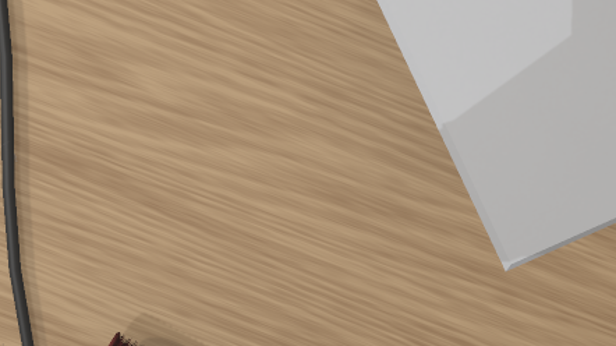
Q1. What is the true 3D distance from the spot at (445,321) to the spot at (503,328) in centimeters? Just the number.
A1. 1.6

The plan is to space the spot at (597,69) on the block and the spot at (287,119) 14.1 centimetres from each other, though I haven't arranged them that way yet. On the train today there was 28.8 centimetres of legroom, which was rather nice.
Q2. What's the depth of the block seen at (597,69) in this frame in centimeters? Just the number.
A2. 13.8

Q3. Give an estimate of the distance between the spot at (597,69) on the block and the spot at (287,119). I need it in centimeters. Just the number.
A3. 9.1

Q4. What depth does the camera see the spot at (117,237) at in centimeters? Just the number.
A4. 22.2

